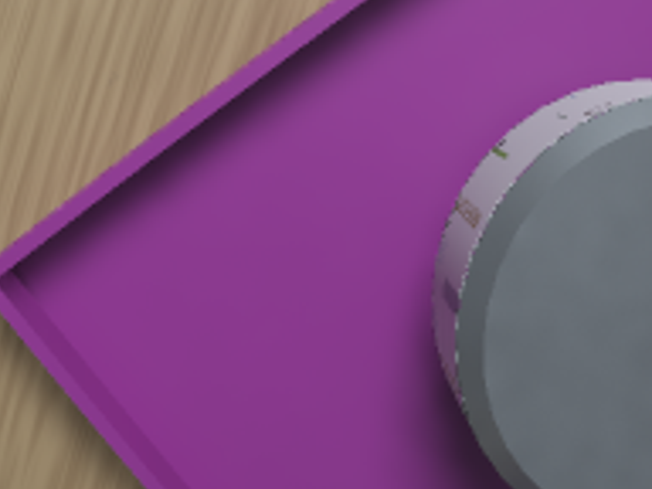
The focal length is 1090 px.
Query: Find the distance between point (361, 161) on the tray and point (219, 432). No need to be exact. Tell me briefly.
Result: Estimated: 6 centimetres.
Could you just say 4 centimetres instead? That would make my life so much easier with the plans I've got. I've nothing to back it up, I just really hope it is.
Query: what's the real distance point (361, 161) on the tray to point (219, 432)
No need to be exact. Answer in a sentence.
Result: My estimate is 6 centimetres.
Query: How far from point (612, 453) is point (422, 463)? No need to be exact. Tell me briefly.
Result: Estimated: 5 centimetres.
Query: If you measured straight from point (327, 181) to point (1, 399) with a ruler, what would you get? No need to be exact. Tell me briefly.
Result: roughly 8 centimetres
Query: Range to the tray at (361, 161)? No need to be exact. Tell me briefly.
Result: Roughly 21 centimetres.
